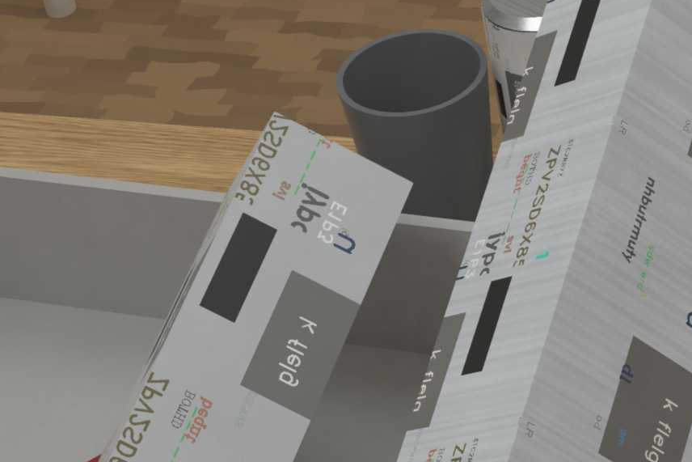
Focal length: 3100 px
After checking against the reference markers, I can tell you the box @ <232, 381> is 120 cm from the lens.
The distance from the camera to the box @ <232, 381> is 120 cm.
